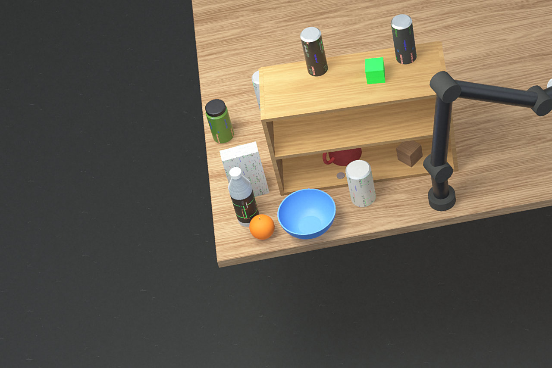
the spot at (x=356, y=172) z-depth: 3.74 m
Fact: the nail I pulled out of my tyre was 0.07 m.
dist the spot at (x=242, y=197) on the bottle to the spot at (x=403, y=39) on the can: 0.58 m
